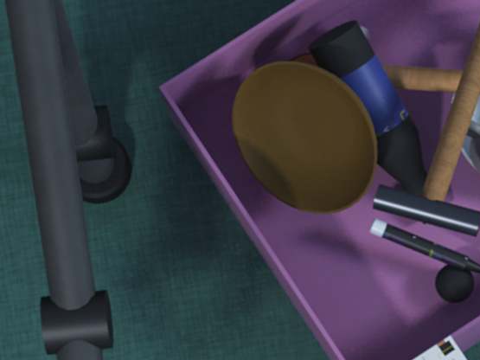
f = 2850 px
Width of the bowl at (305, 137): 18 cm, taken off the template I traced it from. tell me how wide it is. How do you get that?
Real span ≈ 18.0 cm (your figure)
So the width is 18.0 cm.
